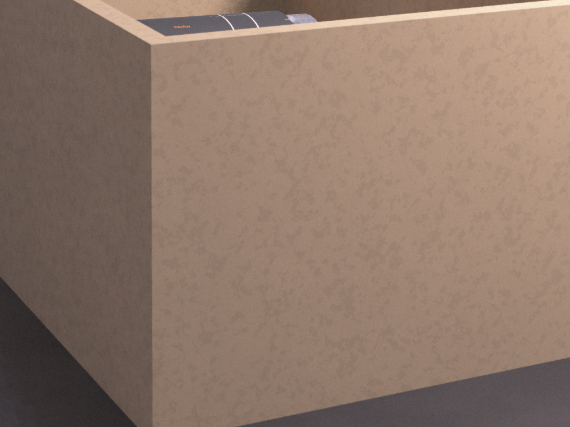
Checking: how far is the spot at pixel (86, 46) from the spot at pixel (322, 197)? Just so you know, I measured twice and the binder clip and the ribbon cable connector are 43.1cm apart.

11.8cm

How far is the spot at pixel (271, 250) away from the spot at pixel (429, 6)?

28.2cm

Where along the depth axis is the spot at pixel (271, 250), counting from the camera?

68.1cm

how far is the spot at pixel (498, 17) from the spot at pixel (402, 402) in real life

17.3cm

